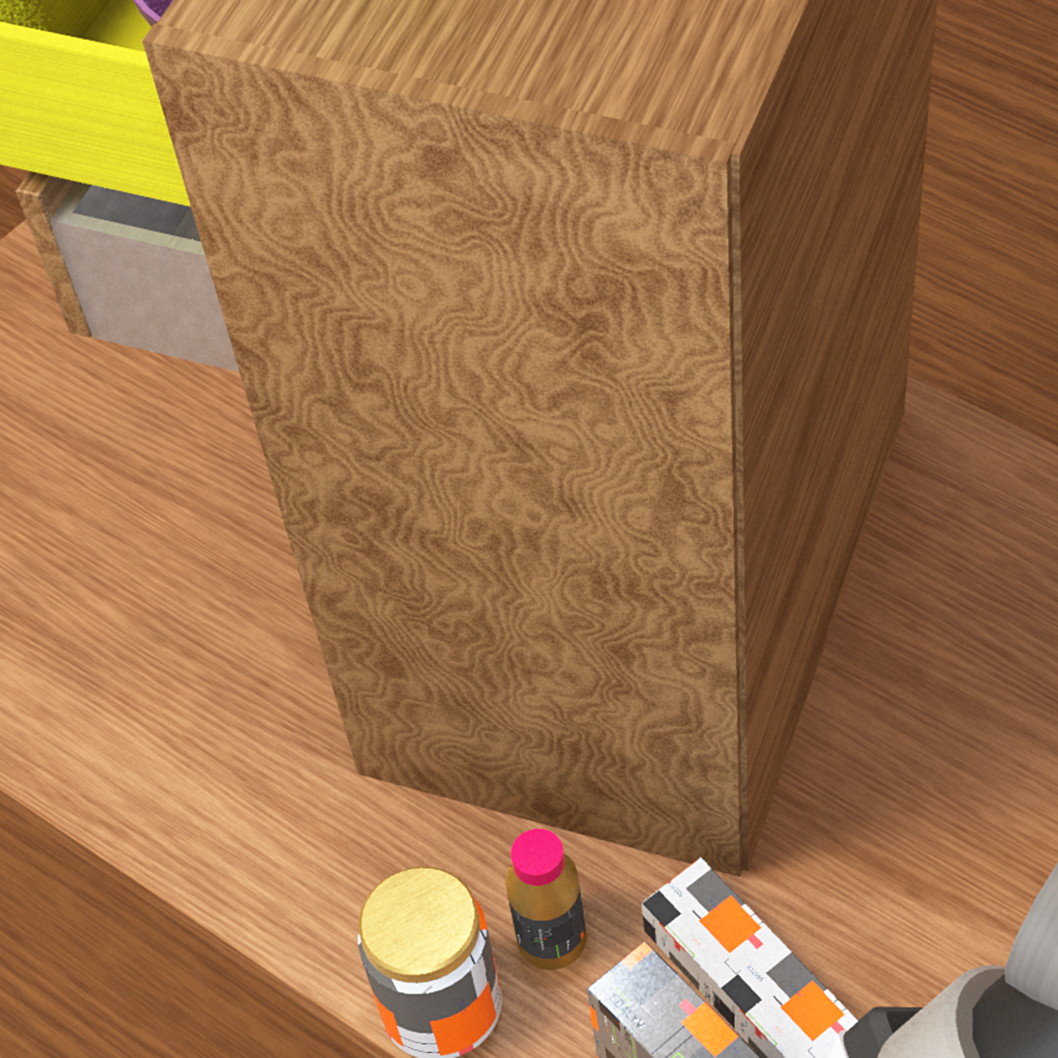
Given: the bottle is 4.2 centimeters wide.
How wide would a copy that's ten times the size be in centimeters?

42

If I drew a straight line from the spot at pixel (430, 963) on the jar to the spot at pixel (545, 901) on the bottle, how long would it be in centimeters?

8.7

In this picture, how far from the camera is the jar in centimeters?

119

